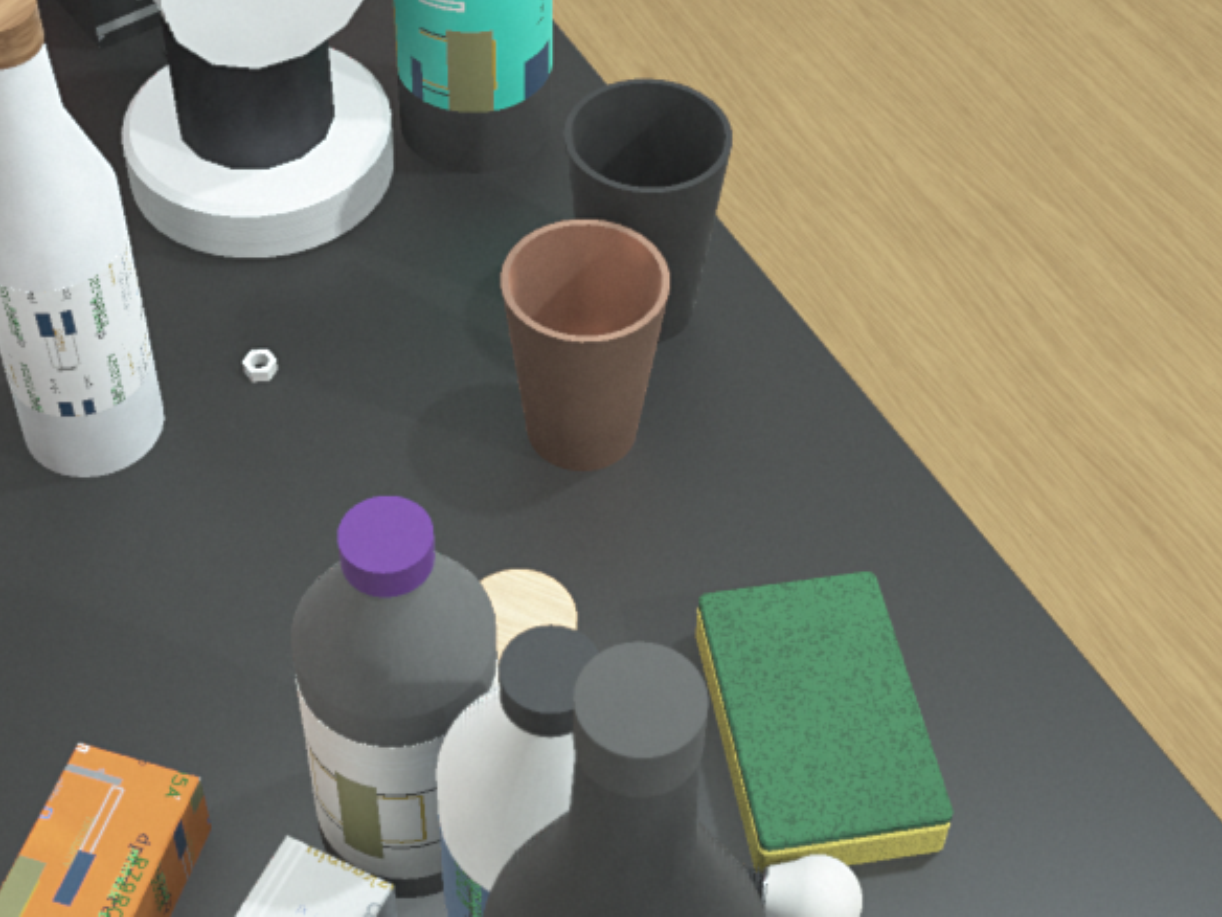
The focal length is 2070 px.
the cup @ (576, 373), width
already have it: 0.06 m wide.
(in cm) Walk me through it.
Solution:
Real size = 6.0 cm (given)
Answer: 6.0 cm
